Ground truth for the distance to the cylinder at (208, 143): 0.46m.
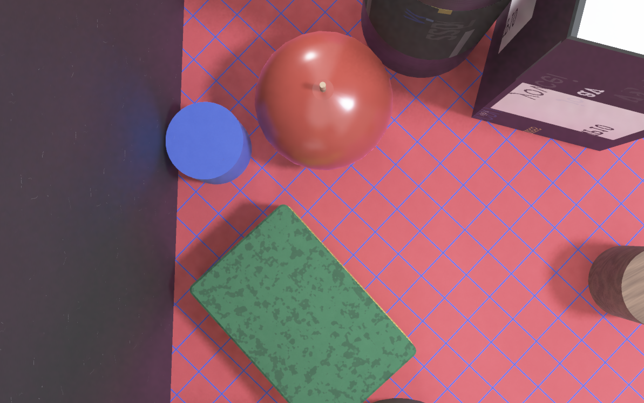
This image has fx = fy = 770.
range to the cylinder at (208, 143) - 0.46m
